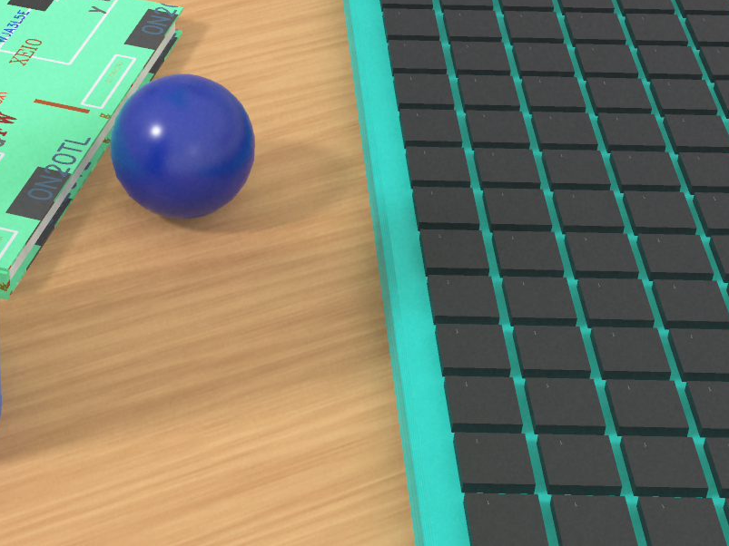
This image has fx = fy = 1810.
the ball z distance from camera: 0.48 m
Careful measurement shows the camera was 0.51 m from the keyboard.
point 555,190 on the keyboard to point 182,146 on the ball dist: 0.11 m
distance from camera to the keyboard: 0.51 m
